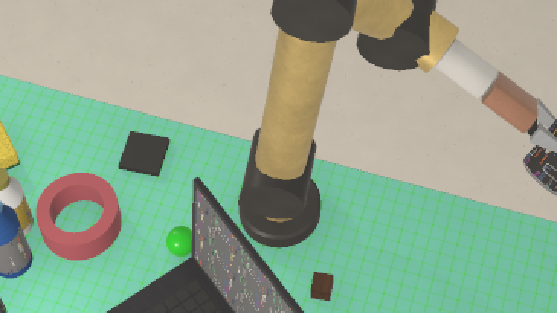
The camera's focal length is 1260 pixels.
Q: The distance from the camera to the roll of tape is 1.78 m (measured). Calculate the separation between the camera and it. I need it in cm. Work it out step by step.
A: Depth = 178.0 cm (your figure)
So the depth is 178.0 cm.
